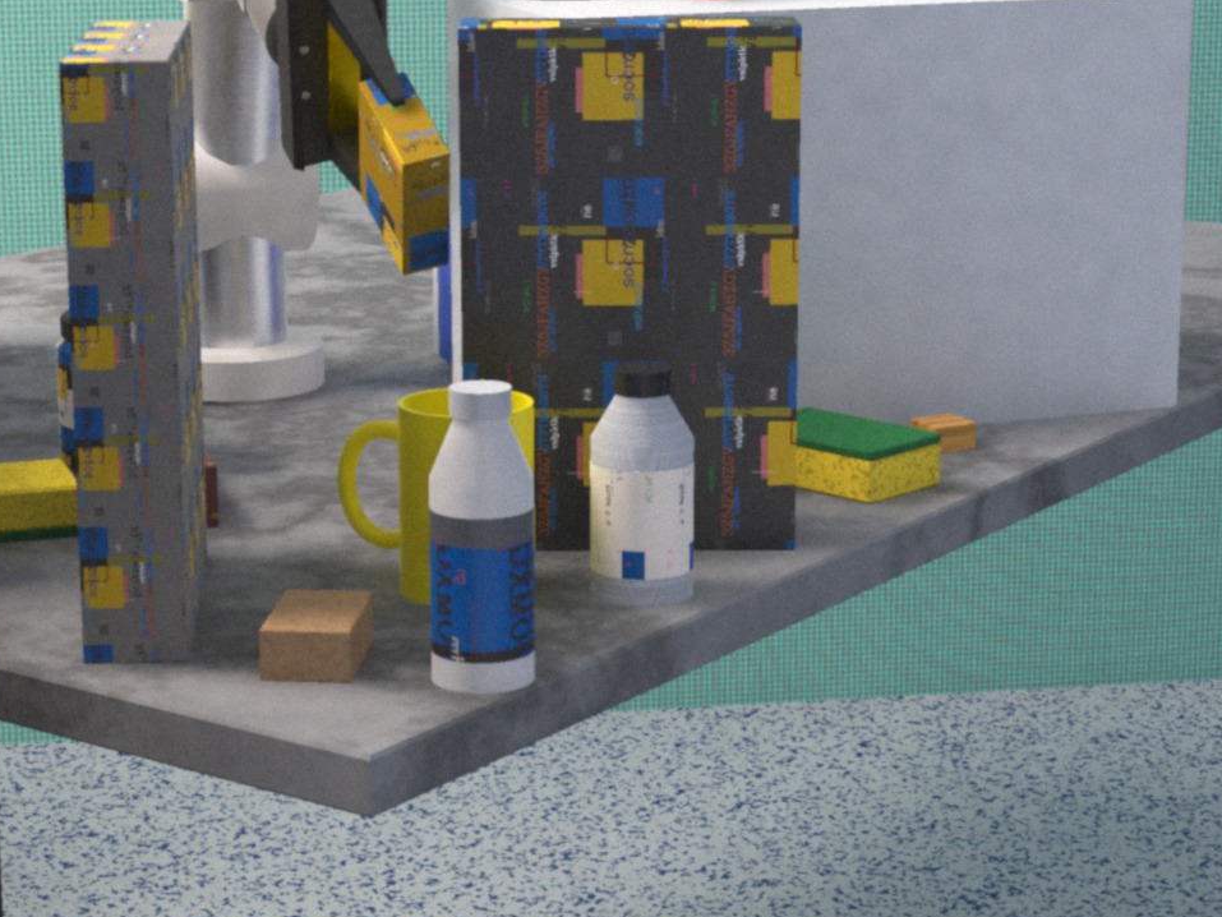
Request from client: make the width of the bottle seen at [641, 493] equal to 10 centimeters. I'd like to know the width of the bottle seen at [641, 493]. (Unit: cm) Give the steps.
Depth ≈ 158.3 cm
Edges: (590, 484), (692, 484)
Span in pixels = 692 − 590 = 102 px
Focal length ≈ 3020 px
Real span = depth × span in pixels ÷ focal length = 158.3 × 102 ÷ 3020 = 5.3 cm
